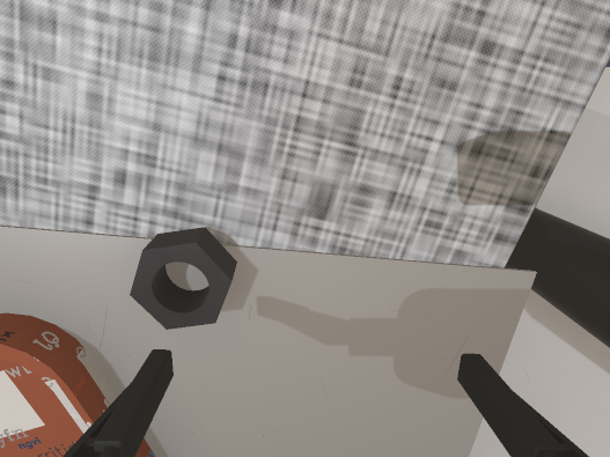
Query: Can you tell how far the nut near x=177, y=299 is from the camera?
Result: 0.168 m.
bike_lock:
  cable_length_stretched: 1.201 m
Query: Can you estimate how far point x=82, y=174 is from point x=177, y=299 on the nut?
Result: 0.069 m.
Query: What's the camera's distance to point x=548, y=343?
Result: 0.46 m.
